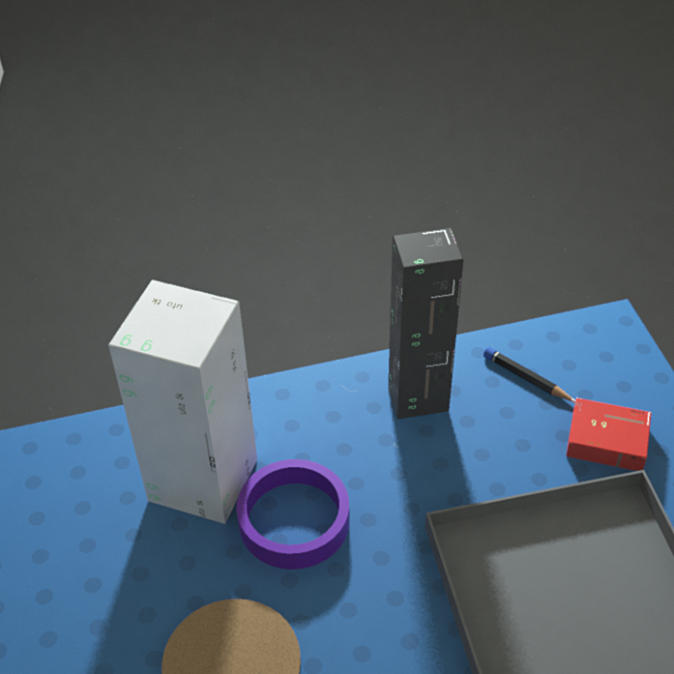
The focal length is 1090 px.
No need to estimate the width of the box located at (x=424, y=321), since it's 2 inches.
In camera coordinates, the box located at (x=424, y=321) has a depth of 32.3 inches.
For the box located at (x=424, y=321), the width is 2 inches.
